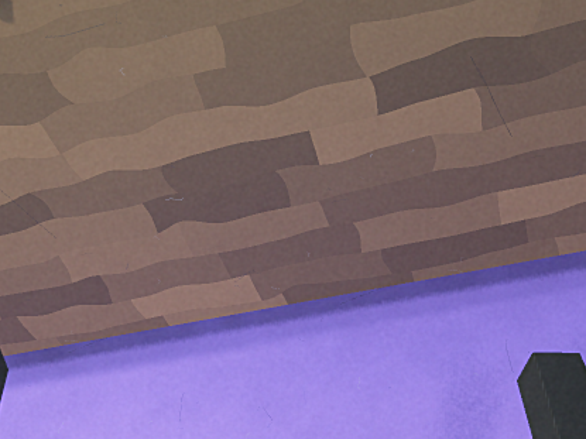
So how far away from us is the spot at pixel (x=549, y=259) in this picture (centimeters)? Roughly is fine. 70 centimetres
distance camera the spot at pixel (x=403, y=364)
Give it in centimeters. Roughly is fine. 67 centimetres
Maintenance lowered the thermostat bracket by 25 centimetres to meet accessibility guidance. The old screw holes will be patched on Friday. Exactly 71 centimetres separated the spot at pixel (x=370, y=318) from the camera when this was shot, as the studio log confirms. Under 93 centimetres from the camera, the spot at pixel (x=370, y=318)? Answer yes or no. yes
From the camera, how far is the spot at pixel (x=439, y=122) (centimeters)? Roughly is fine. 48 centimetres
